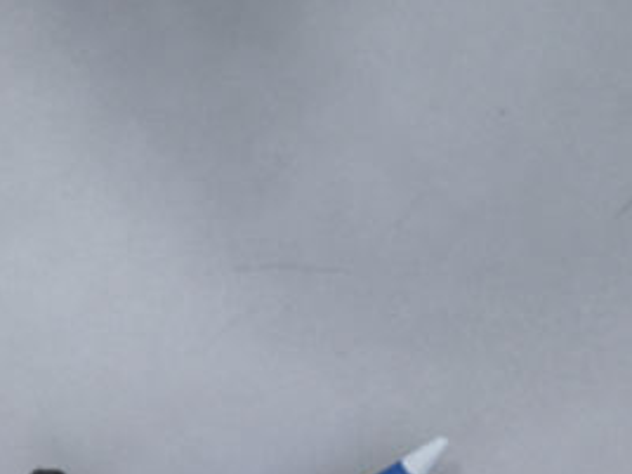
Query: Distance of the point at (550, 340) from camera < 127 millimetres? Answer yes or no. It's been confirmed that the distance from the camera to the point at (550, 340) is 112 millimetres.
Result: Yes
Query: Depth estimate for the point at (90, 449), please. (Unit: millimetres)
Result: 101
